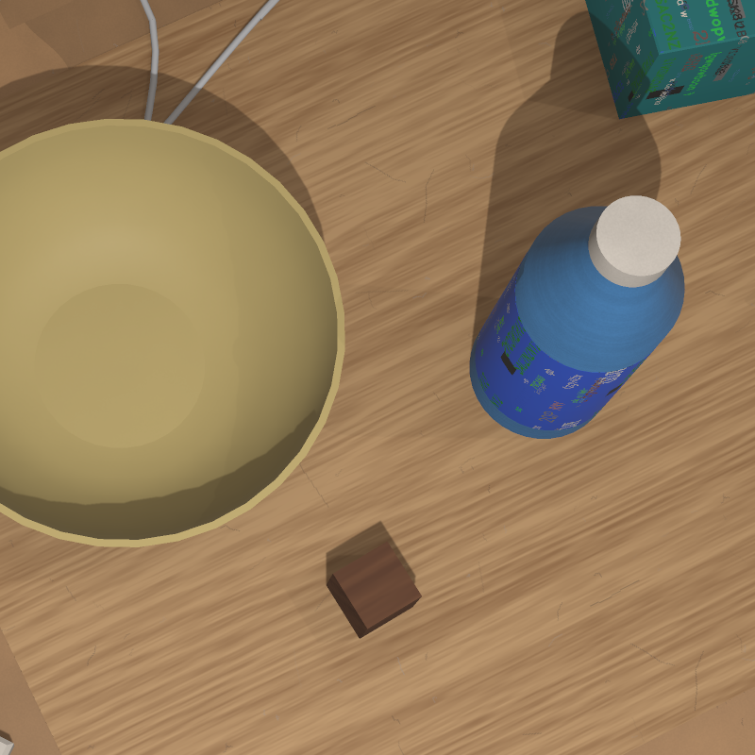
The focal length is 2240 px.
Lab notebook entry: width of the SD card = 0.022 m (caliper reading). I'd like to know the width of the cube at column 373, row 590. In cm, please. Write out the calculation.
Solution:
Depth: about 91.0 cm
Edges: (342, 609), (404, 570)
Apparent size = sqrt((404 - 342)^2 + (609 - 570)^2) = 73 px
Actual size = depth * apparent size / focal length = 91.0 * 73 / 2240 = 3.0 cm
